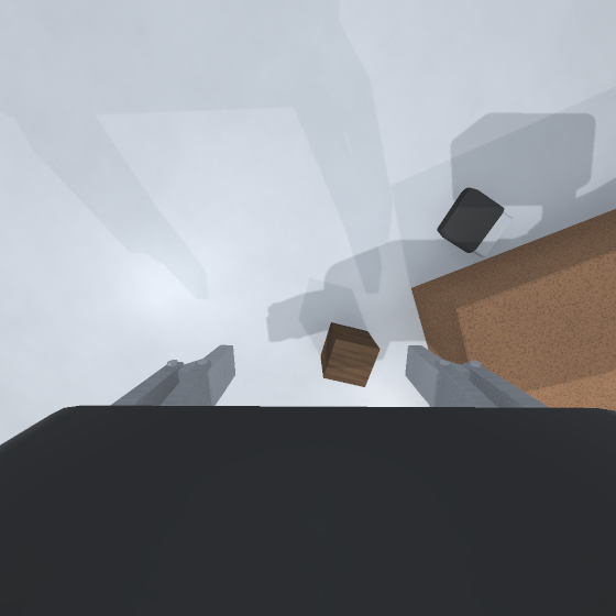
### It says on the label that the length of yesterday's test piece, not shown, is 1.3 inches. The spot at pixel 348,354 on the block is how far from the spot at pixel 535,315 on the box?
~4 inches

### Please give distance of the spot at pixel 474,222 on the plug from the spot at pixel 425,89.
~3.4 inches

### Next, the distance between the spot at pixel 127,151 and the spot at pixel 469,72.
~8.4 inches

